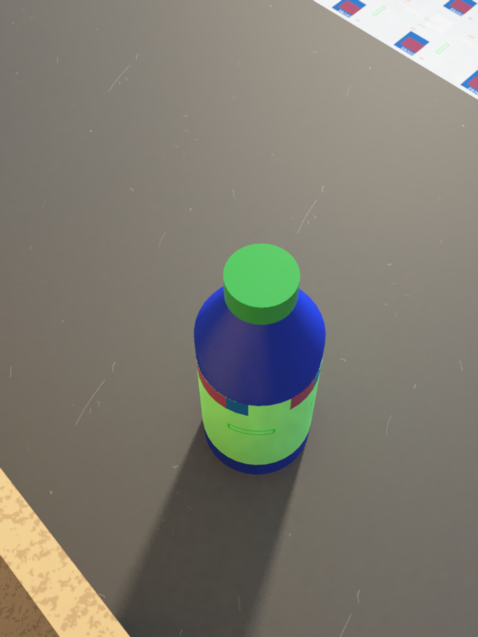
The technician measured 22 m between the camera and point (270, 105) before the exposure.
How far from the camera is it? It looks closer to 22 inches, so I'd double-check that 22 m.
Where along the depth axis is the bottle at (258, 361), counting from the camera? 12.8 inches.
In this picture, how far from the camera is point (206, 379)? 13.8 inches.
